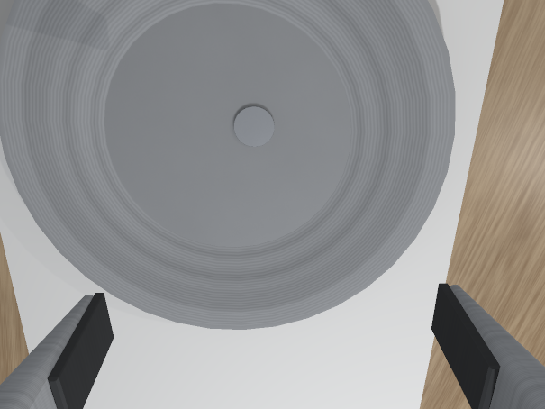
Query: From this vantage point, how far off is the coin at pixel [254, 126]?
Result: Depth: 26.4 cm.
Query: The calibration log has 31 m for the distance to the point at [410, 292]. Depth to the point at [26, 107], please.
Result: It's roughly 25.1 cm from the lens.
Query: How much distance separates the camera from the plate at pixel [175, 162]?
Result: Around 27.6 cm.
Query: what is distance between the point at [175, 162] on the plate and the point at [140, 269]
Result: Straight line: 7.7 cm.
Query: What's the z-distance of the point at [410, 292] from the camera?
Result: Roughly 31.3 cm. The 31 m figure must have the wrong number or unit.
